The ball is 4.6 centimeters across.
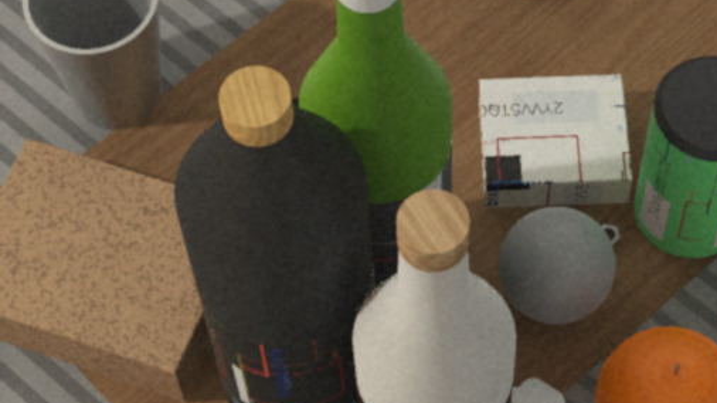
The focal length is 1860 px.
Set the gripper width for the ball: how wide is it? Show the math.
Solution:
True size = 4.6 cm (your figure)
No estimate is needed, so the answer is 4.6 cm.
